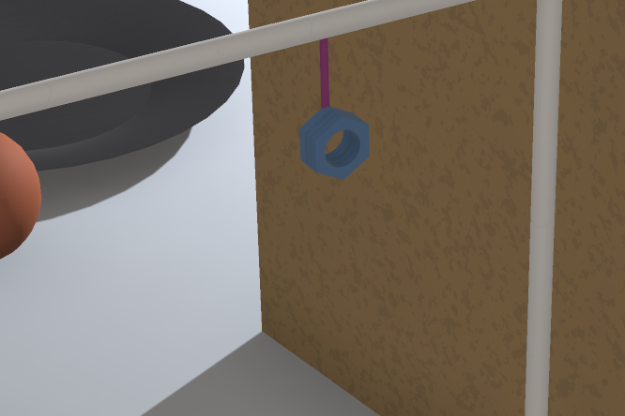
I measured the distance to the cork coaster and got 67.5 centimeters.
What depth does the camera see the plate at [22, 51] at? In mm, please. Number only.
1065
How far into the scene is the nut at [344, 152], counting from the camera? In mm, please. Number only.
569
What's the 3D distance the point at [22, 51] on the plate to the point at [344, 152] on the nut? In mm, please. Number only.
521
